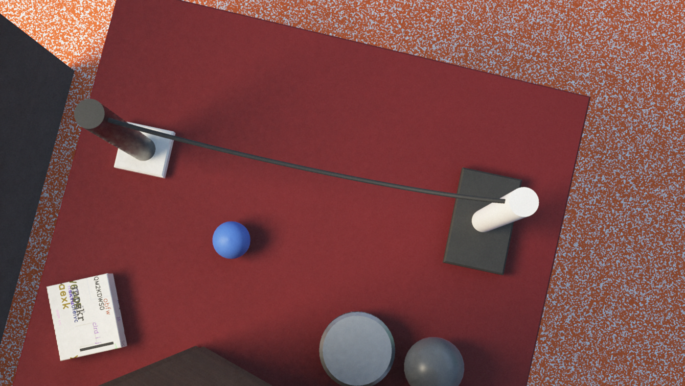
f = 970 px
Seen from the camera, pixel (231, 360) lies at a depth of 1.112 metres.
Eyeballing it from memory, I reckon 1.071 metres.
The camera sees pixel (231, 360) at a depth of 1.112 metres.
